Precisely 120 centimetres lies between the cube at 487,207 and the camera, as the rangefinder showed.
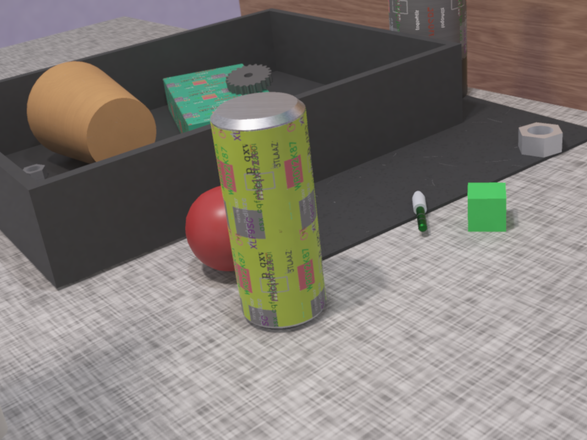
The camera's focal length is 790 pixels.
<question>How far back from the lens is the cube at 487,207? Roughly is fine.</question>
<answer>120 centimetres.</answer>
